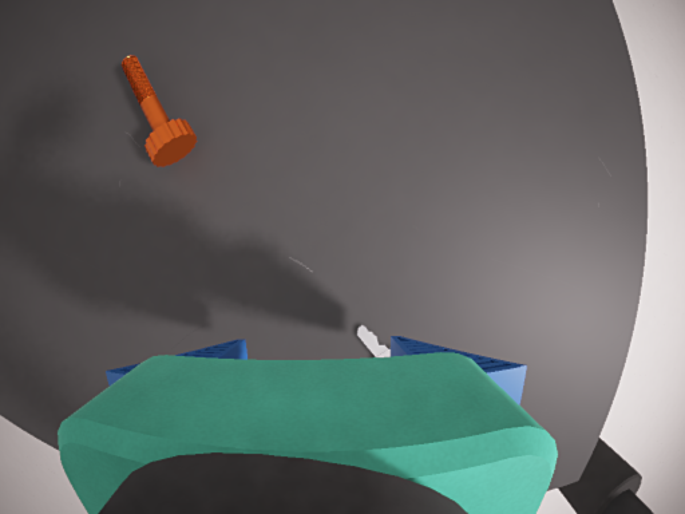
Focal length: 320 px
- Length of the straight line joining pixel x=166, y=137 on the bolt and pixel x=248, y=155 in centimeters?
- Just about 4.8 cm.
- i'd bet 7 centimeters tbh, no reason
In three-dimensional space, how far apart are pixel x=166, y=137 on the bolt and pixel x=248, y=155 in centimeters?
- Straight line: 4.8 cm.
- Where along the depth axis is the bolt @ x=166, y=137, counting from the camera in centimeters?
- 13.9 cm from the camera.
